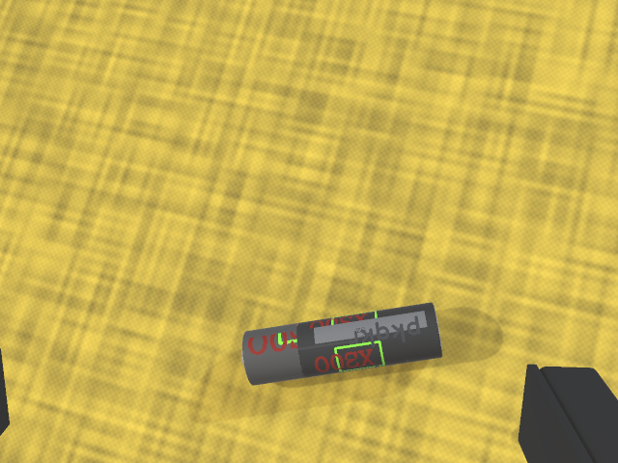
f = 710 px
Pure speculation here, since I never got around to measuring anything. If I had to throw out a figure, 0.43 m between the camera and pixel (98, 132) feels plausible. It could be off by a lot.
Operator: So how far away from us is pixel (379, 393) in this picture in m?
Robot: 0.19
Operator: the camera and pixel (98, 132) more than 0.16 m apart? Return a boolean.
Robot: true
